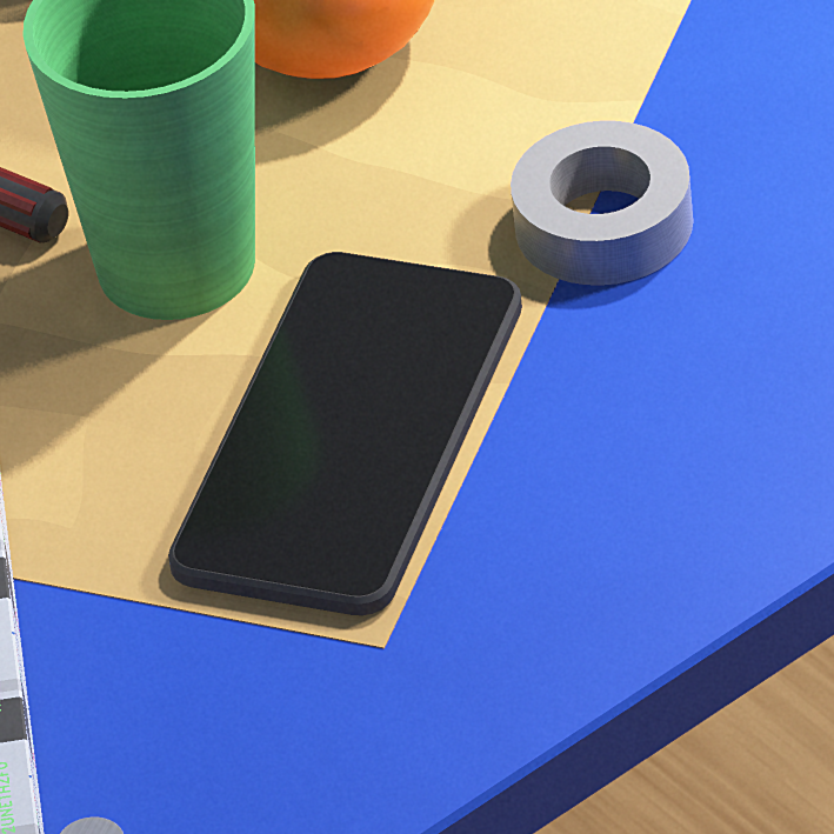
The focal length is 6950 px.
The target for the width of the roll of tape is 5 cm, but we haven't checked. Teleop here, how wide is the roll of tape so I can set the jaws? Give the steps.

Distance from the camera ≈ 218.8 cm
Endpoints: (512, 210), (690, 194)
Size in pixels = √((690 − 512)² + (210 − 194)²) = 179 px
Actual size = distance from the camera × size in pixels / focal length = 218.8 × 179 / 6950 = 5.6 cm
